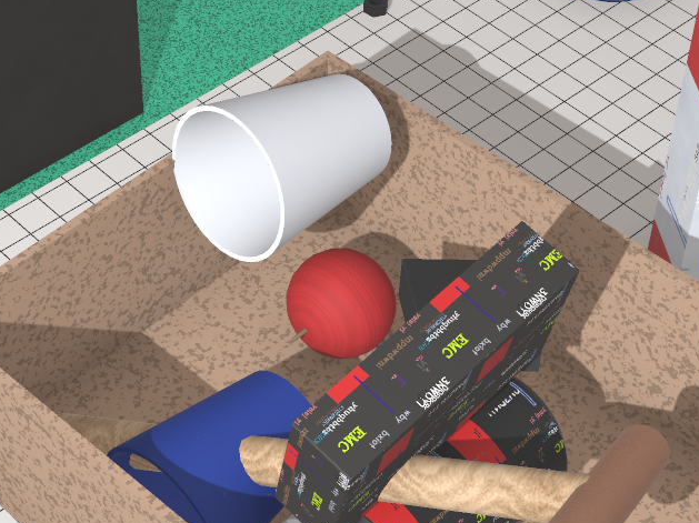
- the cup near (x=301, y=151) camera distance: 0.99m.
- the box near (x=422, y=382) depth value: 0.86m.
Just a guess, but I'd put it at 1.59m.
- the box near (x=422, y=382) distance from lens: 0.86m.
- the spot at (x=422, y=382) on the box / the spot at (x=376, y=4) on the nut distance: 0.53m.
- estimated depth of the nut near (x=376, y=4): 1.33m.
